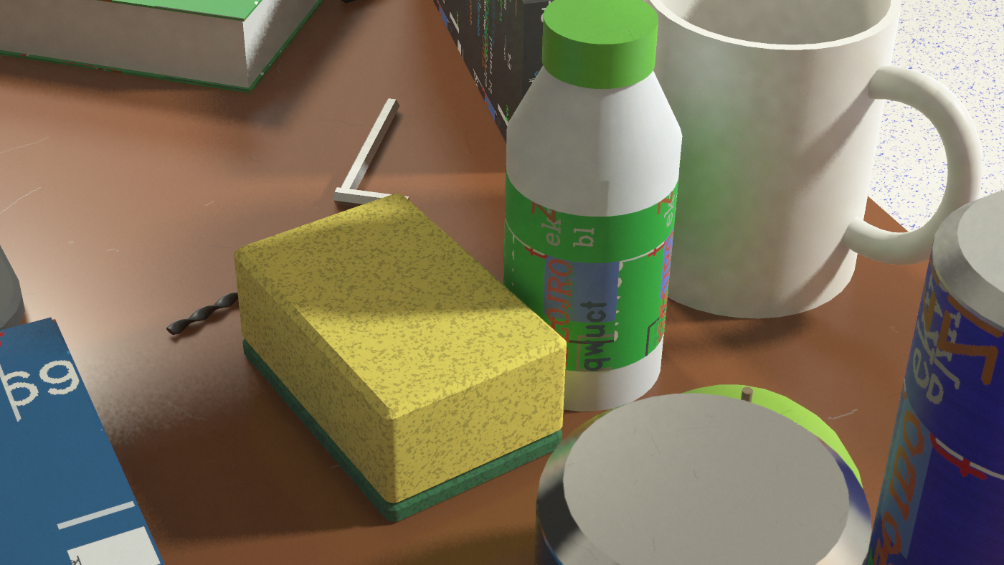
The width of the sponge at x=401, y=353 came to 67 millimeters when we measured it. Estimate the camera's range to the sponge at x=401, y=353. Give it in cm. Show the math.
Real size ≈ 6.7 cm (given)
Edge pixels: (306, 426), (487, 271)
Size in the image = √((487 − 306)² + (426 − 271)²) = 238 px
Focal length ≈ 1640 px
Distance from the camera = focal length × real size ÷ size in the image = 1640 × 6.7 ÷ 238 = 46.2 cm
